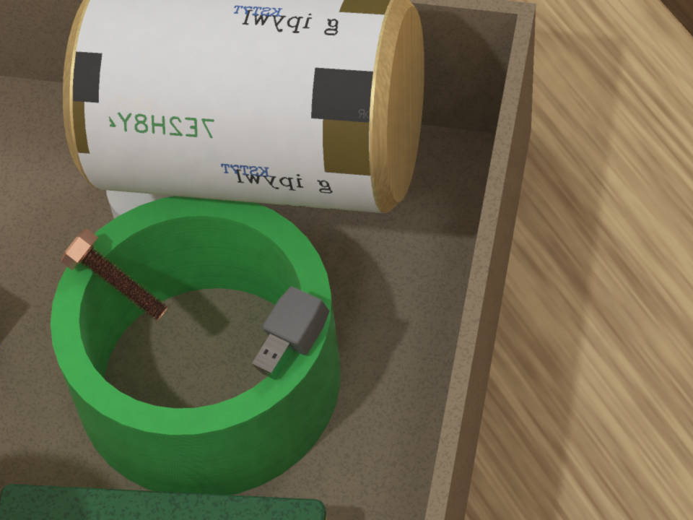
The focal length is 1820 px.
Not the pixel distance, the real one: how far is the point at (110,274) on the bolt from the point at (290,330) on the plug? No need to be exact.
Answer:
I get 0.07m.
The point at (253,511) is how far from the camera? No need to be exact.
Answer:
It's about 0.59m away.
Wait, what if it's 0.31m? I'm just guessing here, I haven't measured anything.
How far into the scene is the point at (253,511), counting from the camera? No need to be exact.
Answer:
Around 0.59m.
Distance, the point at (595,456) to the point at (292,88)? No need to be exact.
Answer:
It comes to 0.17m.
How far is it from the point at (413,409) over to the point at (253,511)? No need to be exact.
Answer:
roughly 0.08m
